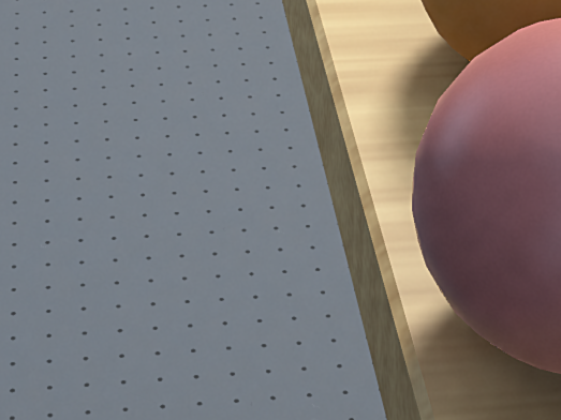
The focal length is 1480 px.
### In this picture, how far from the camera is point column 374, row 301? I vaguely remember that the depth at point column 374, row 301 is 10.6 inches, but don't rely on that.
Along the camera's viewing axis, point column 374, row 301 is 12.5 inches out.

